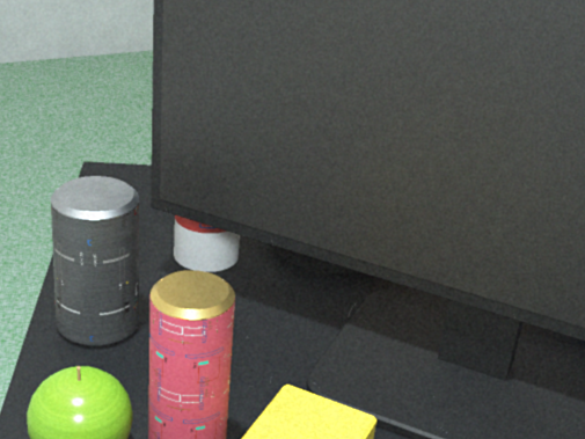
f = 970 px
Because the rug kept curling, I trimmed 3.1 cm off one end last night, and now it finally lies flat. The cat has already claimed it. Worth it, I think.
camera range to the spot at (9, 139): 270.5 cm.
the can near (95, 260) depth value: 72.1 cm.
